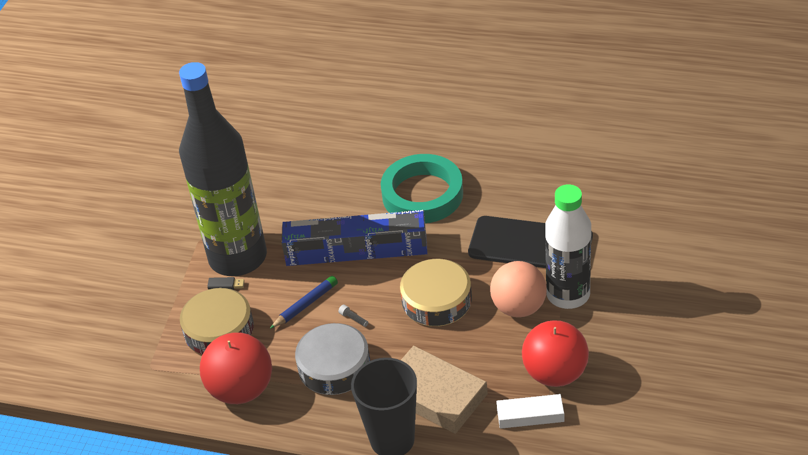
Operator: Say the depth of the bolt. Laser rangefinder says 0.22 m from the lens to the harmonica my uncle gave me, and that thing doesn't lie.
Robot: about 1.69 m
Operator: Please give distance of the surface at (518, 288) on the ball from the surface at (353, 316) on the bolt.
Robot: about 0.21 m
